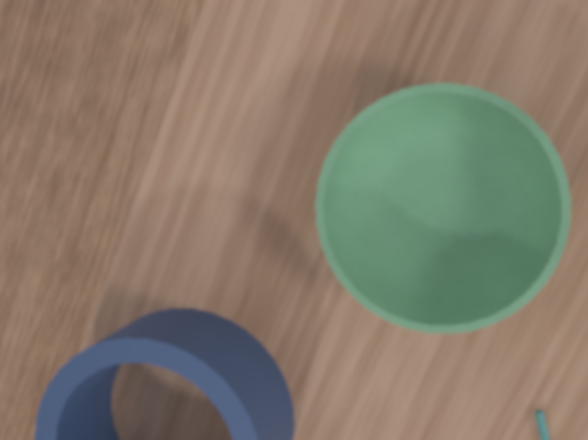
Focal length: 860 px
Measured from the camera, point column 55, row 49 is 136cm away.
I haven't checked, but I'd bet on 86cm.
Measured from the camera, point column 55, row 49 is 136cm away.
